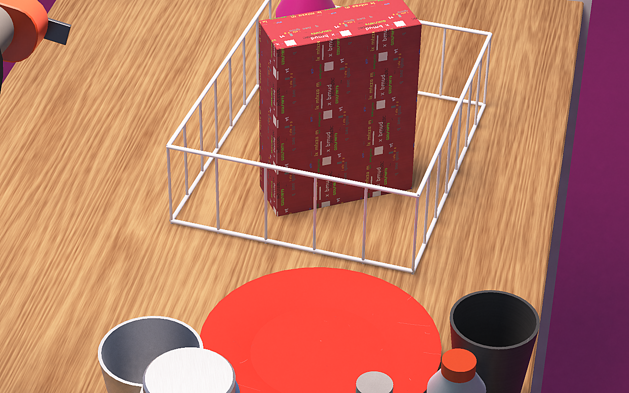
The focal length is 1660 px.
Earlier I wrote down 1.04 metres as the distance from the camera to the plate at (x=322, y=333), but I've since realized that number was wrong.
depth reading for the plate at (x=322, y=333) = 1.62 metres.
